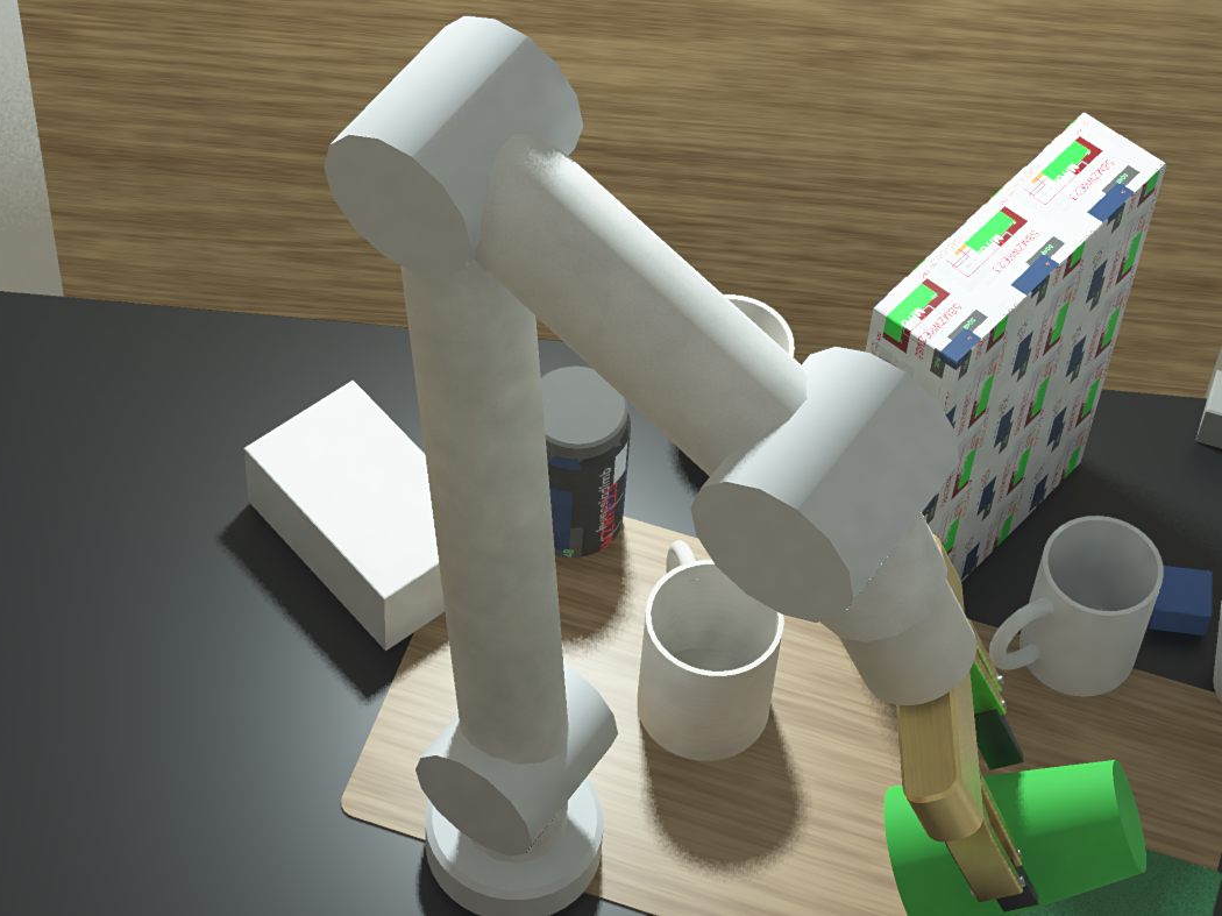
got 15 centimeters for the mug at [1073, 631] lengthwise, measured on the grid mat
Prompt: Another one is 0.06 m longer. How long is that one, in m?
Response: 0.21 m

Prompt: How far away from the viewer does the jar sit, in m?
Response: 2.56 m

